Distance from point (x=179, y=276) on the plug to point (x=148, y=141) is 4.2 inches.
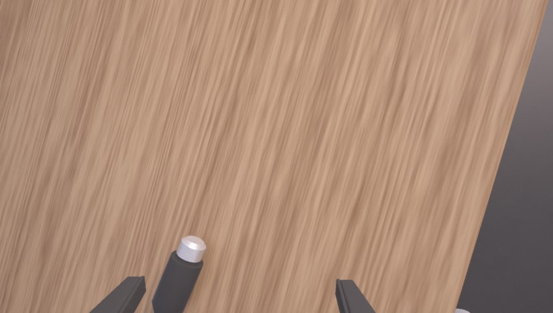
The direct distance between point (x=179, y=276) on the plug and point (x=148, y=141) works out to 4.2 inches.
